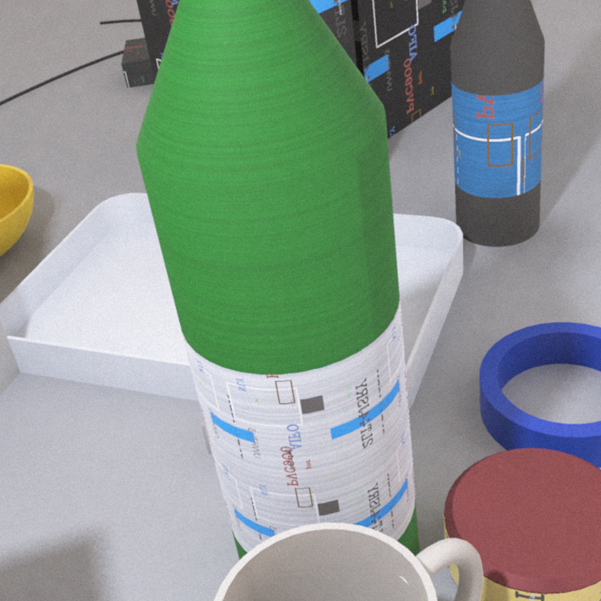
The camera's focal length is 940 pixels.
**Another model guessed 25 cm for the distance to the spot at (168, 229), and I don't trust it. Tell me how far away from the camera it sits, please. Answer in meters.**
Seen from the camera, the spot at (168, 229) lies at a depth of 0.323 m.

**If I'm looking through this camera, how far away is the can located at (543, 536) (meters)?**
Measured from the camera, the can located at (543, 536) is 0.414 m away.

